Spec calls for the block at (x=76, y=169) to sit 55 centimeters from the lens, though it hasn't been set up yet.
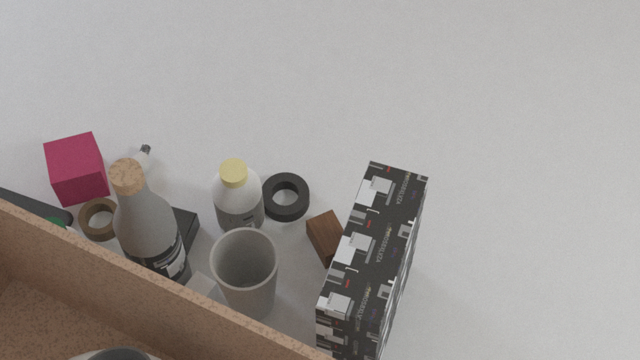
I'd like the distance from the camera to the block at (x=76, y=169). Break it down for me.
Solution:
Physical size ≈ 6.1 cm
Edge pixels: (49, 176), (103, 162)
Size in pixels = √((103 - 49)² + (176 - 162)²) = 56 px
Focal length ≈ 900 px
Distance = focal length × physical size / size in pixels = 900 × 6.1 / 56 = 98.0 cm
